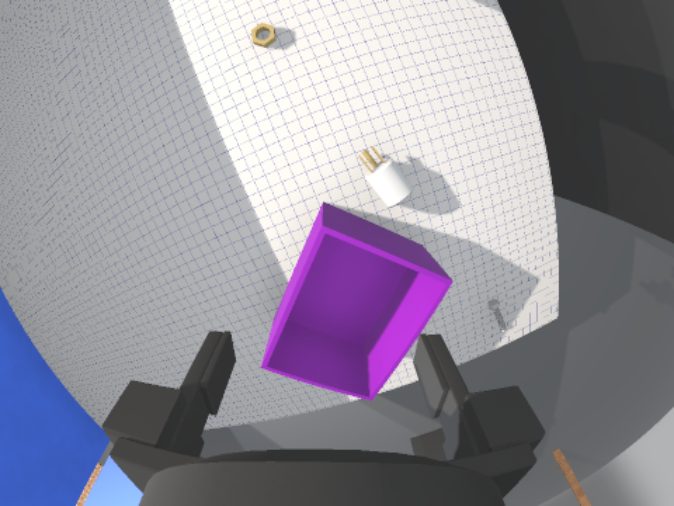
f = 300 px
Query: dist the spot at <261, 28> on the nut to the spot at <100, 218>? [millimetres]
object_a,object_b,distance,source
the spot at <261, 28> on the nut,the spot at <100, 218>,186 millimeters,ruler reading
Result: 186 millimeters
